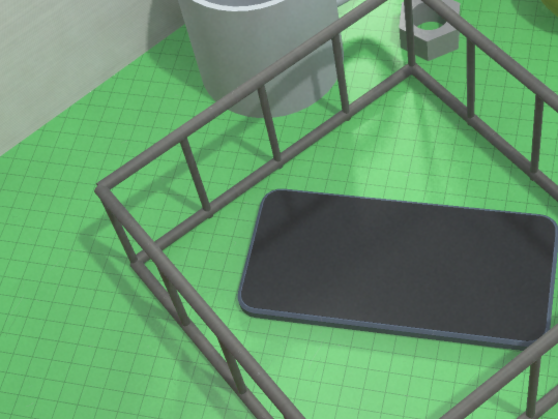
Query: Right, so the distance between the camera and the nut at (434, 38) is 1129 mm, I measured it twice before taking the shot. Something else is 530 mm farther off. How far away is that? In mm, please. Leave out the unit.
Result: 1659
